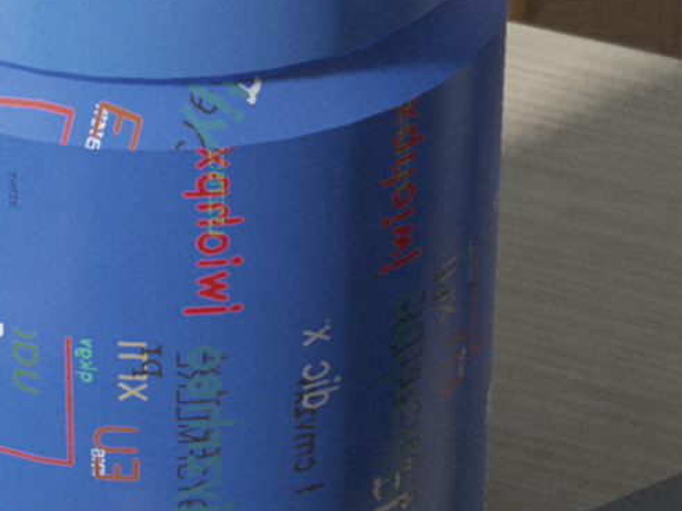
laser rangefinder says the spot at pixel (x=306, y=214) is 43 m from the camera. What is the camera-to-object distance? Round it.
It looks closer to 43 cm, so I'd double-check that 43 m.
